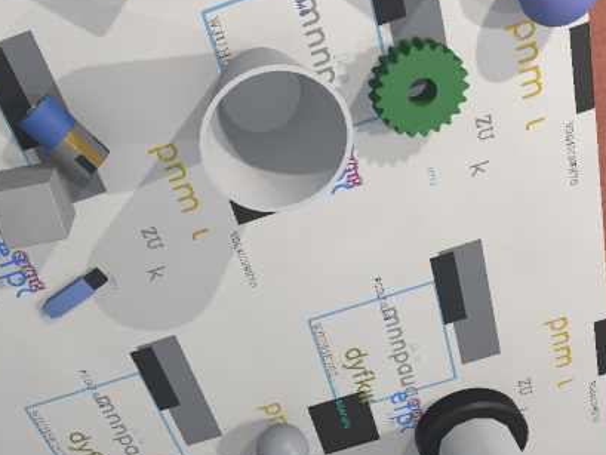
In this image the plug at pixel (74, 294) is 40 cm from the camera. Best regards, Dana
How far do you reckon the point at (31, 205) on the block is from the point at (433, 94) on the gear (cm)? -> Approx. 21.6 cm
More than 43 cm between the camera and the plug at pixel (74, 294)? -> No
